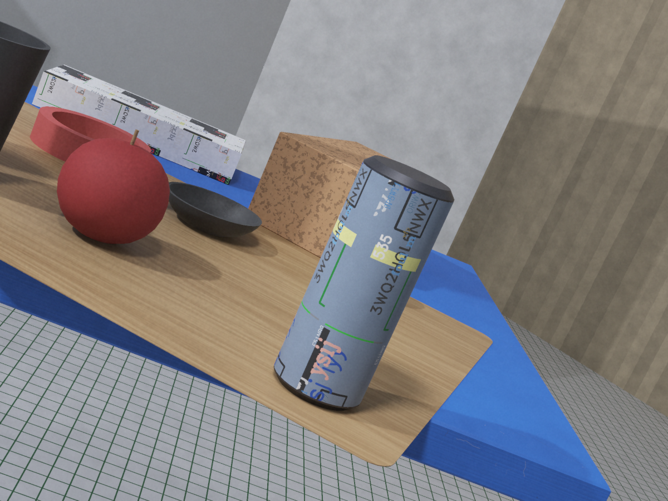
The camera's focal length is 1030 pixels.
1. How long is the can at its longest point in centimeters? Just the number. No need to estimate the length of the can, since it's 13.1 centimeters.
13.1
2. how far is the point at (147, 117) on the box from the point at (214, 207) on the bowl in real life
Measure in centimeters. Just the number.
17.4
